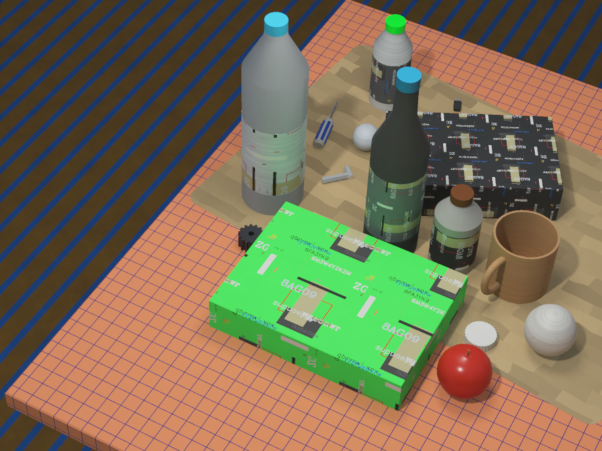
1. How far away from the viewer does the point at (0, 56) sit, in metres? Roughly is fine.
About 3.3 meters.
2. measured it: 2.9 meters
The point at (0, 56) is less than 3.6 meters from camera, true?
Yes.
